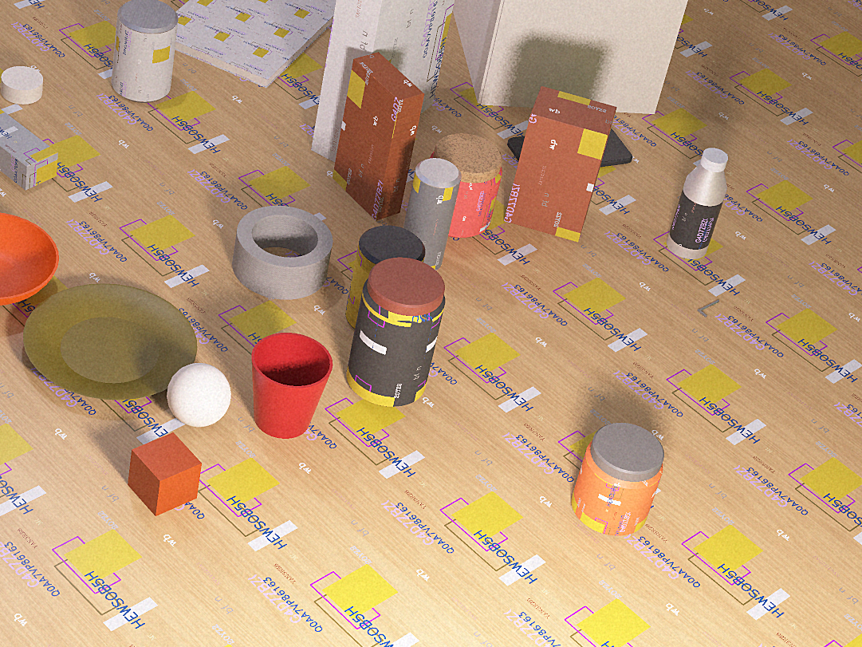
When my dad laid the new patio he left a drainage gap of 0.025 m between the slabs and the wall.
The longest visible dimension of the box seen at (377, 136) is 0.18 m.
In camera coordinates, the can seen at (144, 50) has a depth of 2.62 m.
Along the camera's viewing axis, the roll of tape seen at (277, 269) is 2.41 m out.
